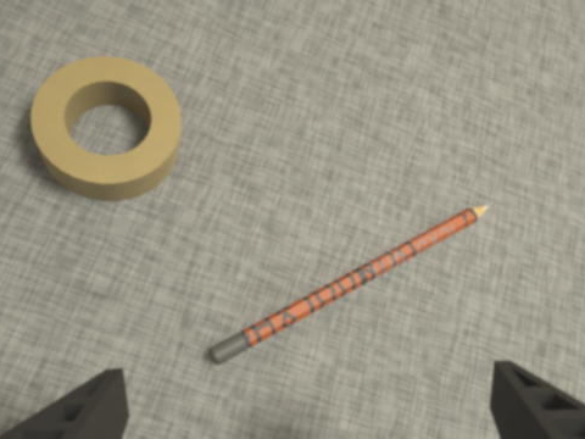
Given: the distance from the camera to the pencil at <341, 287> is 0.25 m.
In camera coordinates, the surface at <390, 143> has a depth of 0.29 m.
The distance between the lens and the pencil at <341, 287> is 0.25 m.
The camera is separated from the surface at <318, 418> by 0.24 m.
